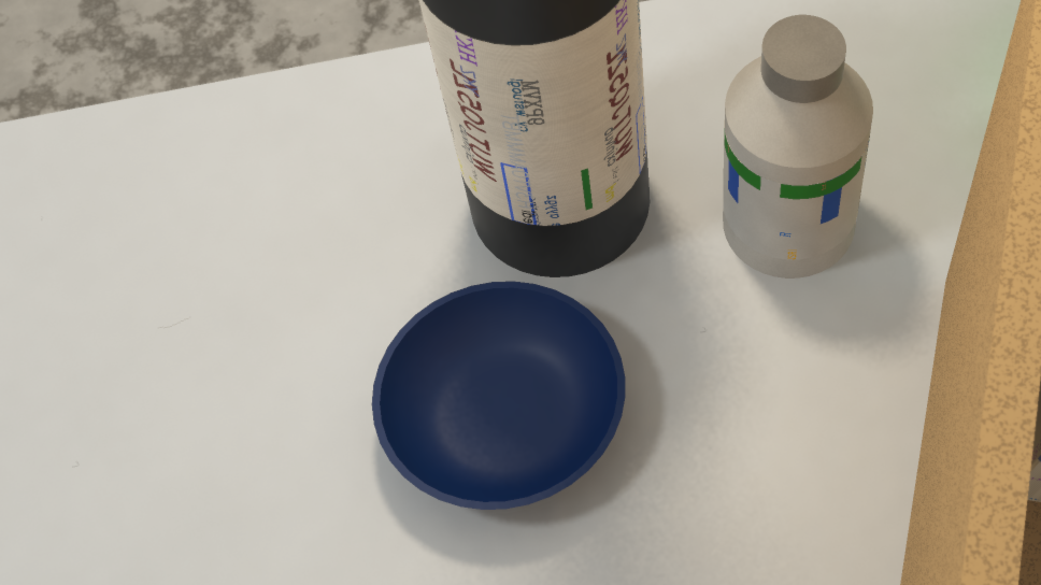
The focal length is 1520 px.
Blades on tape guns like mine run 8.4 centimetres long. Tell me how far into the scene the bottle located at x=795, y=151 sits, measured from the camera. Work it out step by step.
True size: about 5.3 cm
Edges: (724, 143), (867, 149)
Size in pixels = sqrt((867 - 724)^2 + (149 - 143)^2) = 143 px
Depth = focal length * true size / size in pixels = 1520 * 5.3 / 143 = 56.3 cm
